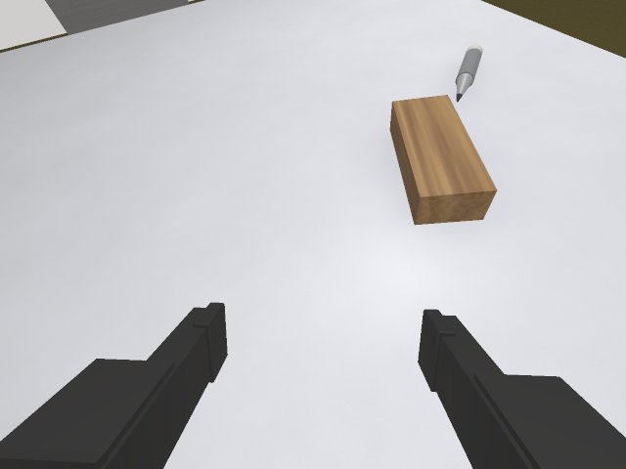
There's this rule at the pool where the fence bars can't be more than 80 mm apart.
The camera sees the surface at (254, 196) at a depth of 212 mm.
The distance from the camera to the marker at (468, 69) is 250 mm.
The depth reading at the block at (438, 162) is 174 mm.
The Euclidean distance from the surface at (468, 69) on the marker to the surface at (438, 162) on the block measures 133 mm.
